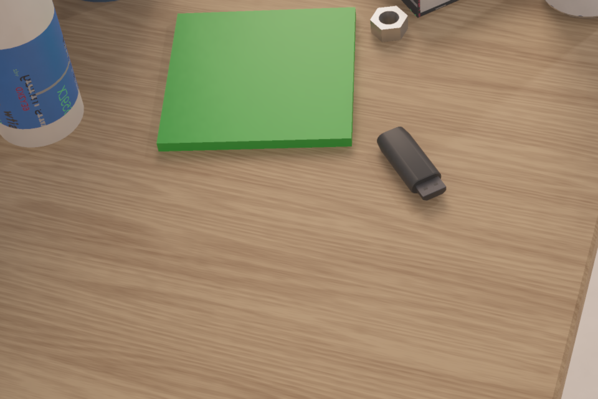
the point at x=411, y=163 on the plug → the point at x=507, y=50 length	112 mm
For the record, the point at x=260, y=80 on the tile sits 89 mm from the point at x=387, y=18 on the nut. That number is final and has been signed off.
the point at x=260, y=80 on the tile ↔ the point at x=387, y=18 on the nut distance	89 mm
